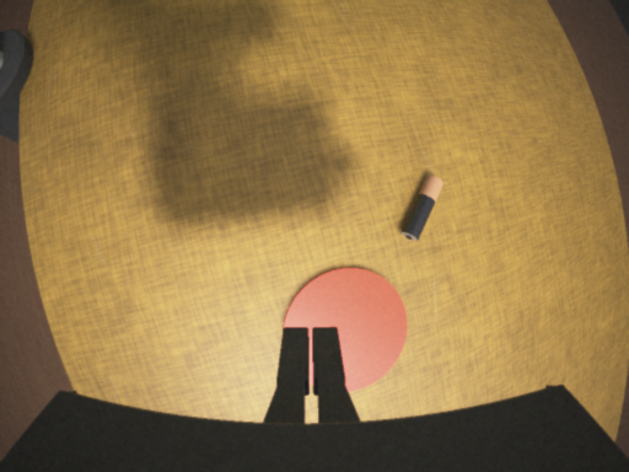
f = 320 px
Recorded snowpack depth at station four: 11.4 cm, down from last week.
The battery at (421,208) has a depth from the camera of 22.2 cm.
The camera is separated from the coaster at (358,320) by 21.9 cm.
